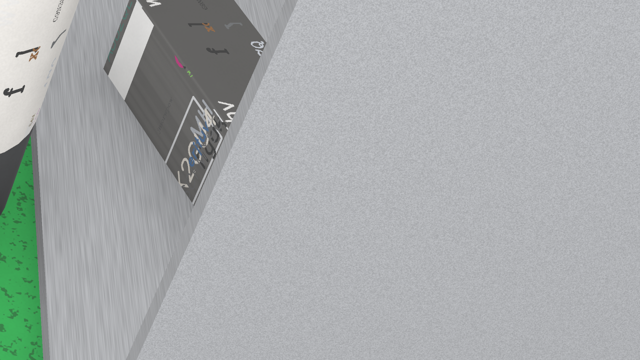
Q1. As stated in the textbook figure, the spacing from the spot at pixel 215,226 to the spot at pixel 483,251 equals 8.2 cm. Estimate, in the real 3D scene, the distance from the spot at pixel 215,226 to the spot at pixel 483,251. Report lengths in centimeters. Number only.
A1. 8.2

